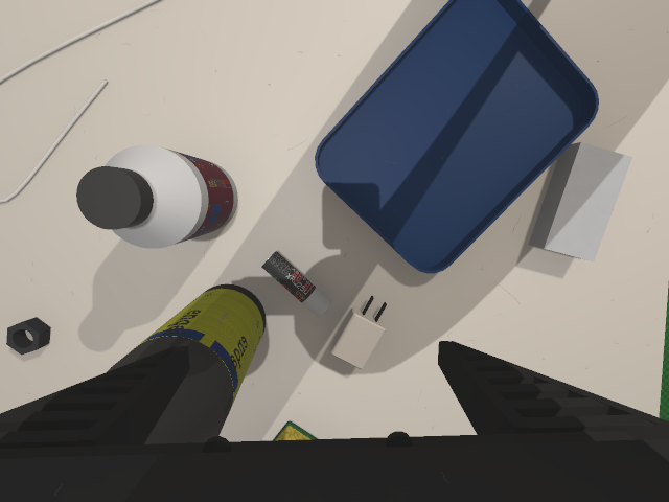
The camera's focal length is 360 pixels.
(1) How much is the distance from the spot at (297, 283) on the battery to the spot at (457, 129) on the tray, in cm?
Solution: 18.4
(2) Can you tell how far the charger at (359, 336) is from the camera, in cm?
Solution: 30.3
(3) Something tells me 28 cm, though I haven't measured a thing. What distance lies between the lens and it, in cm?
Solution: 30.3
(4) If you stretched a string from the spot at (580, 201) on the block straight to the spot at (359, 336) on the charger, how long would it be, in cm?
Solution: 21
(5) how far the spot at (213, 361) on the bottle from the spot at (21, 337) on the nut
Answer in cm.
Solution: 23.7
